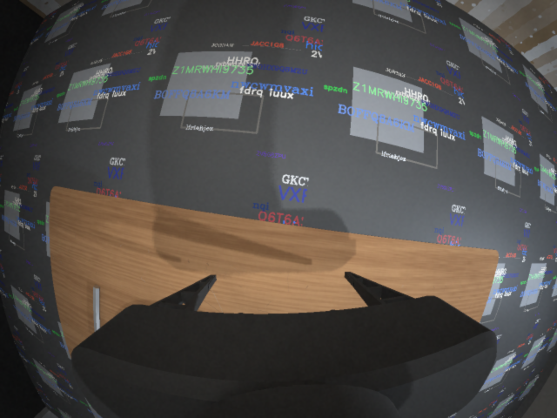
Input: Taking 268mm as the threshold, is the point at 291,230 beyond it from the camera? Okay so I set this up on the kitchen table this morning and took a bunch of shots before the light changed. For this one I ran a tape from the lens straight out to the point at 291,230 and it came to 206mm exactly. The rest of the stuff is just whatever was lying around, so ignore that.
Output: no
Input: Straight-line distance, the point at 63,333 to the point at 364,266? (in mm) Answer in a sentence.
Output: It comes to 458mm.
